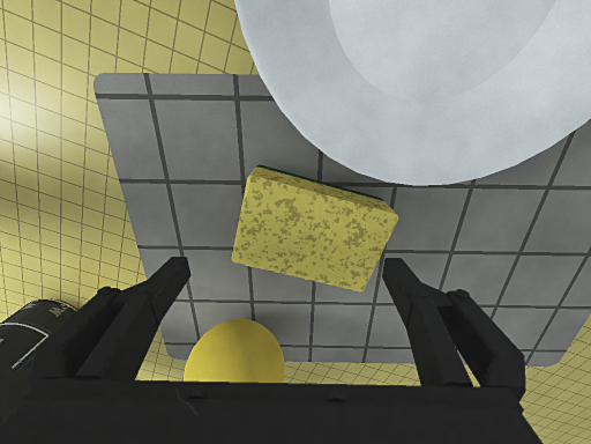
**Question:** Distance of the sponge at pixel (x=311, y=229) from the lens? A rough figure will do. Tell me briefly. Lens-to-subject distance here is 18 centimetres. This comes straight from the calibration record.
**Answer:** Relative to the camera, the sponge at pixel (x=311, y=229) sits at a depth of 18 centimetres.

